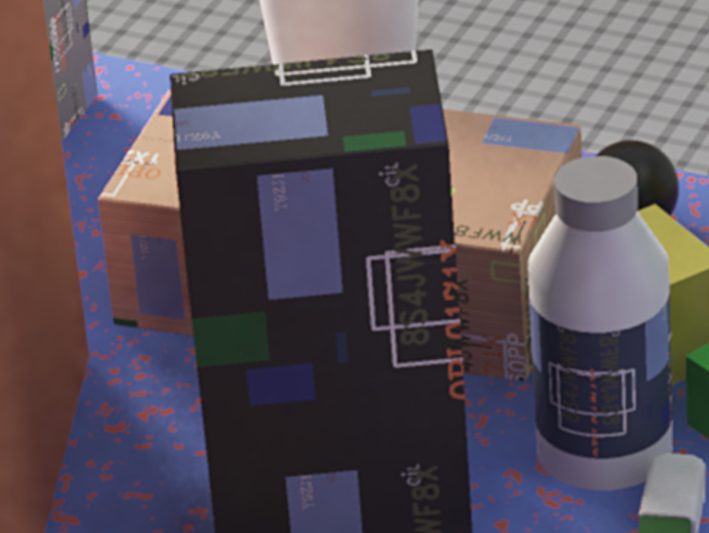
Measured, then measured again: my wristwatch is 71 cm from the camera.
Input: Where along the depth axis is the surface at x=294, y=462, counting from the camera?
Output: About 134 cm.
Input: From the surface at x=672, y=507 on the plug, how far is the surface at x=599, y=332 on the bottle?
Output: About 7 cm.
